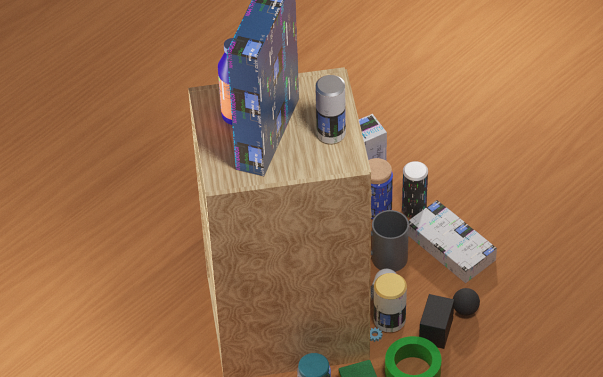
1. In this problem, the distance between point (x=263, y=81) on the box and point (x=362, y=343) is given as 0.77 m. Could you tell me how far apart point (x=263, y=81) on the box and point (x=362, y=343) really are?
0.77 m
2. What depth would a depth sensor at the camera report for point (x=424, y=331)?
3.9 m
